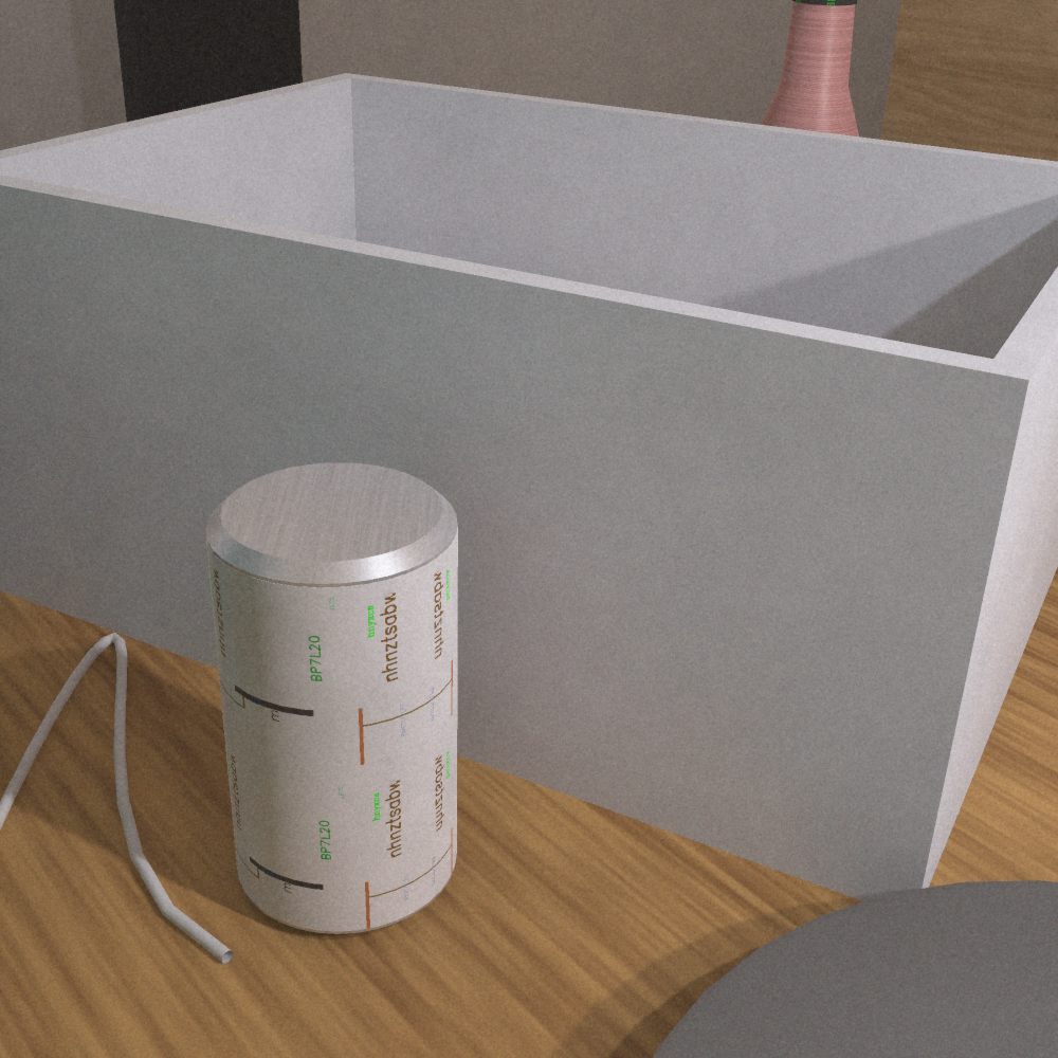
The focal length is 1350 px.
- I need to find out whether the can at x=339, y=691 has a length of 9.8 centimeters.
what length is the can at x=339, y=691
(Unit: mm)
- 132 mm.
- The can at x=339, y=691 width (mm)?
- 63 mm.
